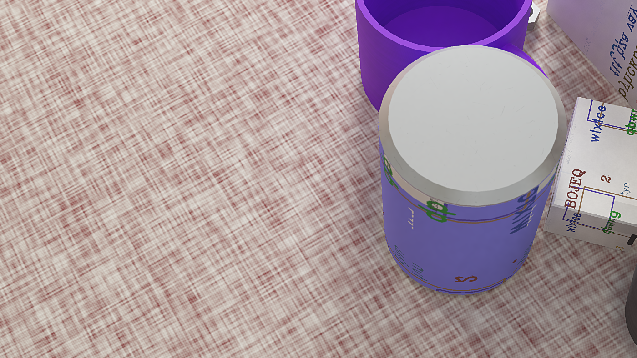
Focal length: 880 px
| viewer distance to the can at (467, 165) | 0.34 meters |
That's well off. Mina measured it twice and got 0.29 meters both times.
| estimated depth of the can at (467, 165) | 0.29 meters |
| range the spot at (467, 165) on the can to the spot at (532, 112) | 0.03 meters |
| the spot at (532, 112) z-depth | 0.3 meters |
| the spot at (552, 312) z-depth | 0.36 meters |
